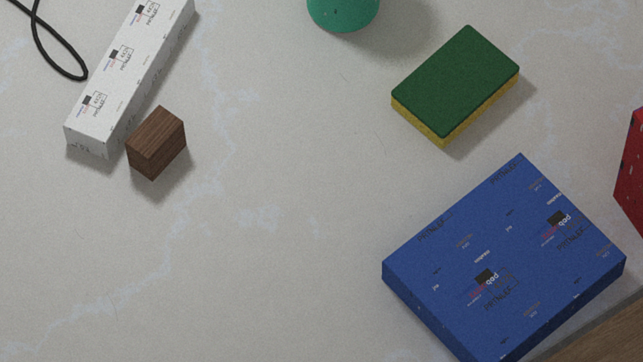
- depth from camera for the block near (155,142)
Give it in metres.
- 2.02 m
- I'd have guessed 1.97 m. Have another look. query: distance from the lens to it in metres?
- 2.02 m
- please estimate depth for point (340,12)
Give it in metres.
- 2.09 m
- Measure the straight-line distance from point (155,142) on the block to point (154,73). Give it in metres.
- 0.1 m
